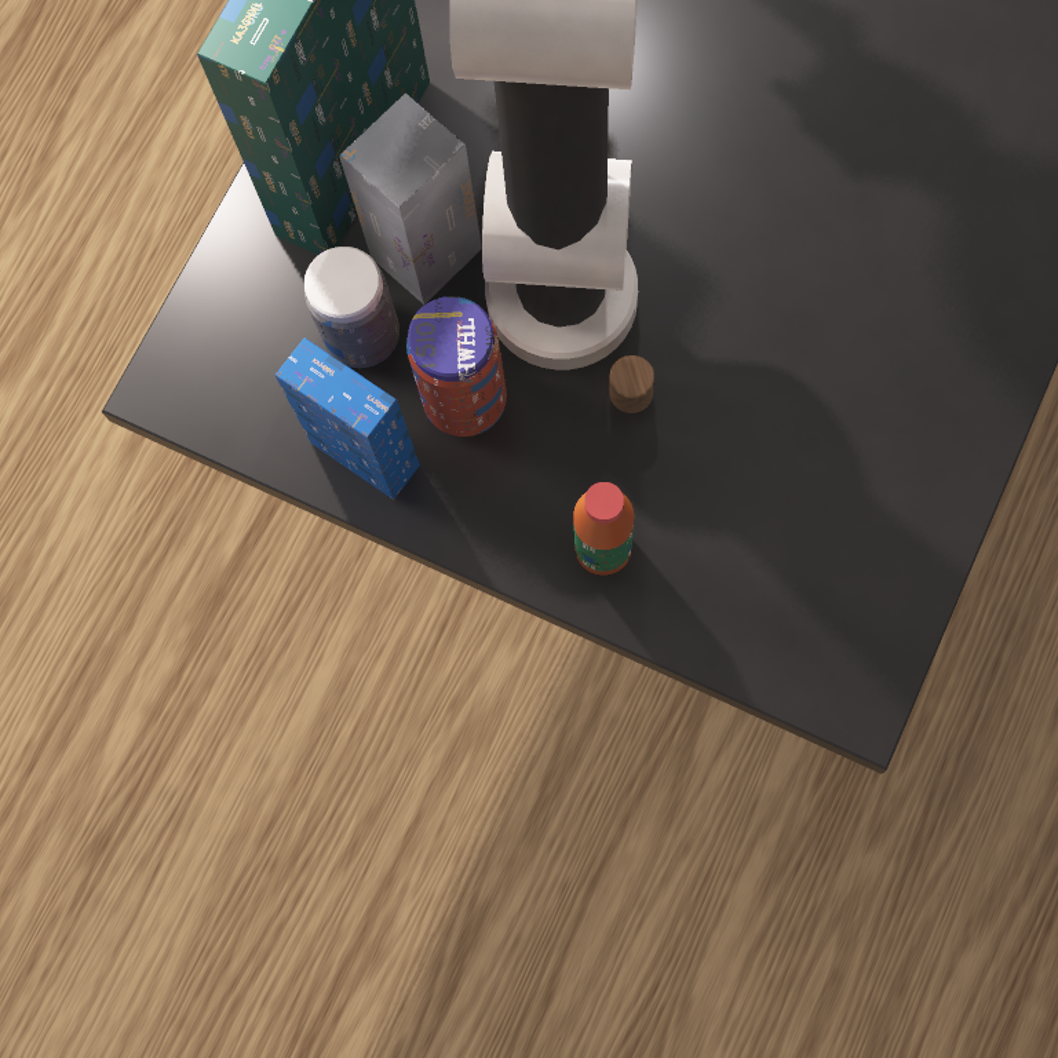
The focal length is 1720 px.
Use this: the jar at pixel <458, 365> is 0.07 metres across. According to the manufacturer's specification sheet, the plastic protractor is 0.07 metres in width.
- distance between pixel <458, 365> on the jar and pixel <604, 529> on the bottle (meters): 0.17
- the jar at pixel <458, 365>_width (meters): 0.07
